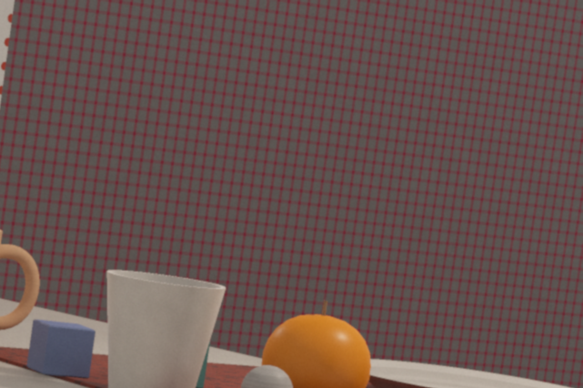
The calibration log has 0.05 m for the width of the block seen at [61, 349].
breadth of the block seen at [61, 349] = 0.05 m
